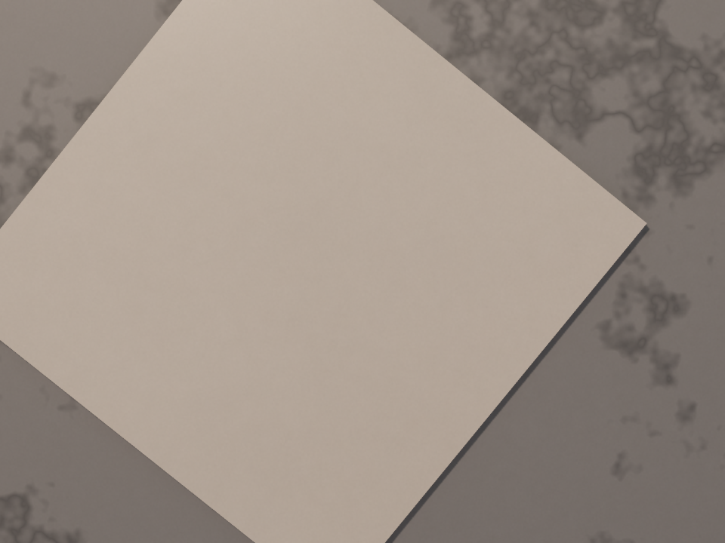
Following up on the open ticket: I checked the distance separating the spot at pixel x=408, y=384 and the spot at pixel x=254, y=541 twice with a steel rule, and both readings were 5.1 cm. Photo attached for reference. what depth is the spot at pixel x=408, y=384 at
about 41.5 cm
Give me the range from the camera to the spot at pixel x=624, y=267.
about 41.6 cm
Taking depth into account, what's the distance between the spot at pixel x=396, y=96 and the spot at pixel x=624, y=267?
about 6.6 cm
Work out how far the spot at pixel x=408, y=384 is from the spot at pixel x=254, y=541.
5.1 cm
